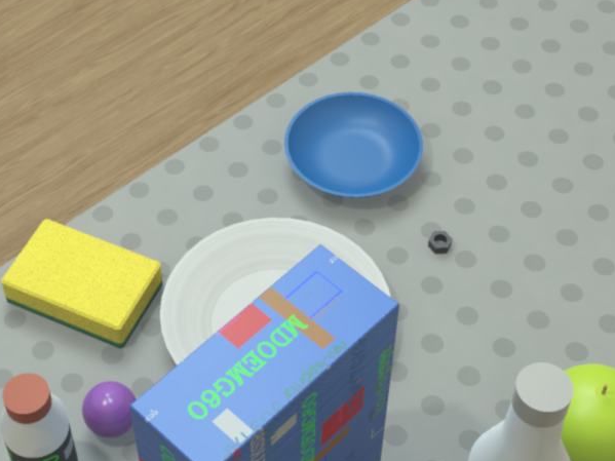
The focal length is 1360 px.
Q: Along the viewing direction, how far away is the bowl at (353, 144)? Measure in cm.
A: 113.2 centimetres.
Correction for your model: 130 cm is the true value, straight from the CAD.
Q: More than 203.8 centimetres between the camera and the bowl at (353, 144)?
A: No.
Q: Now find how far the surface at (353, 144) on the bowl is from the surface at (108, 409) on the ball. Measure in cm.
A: 37.4 centimetres.
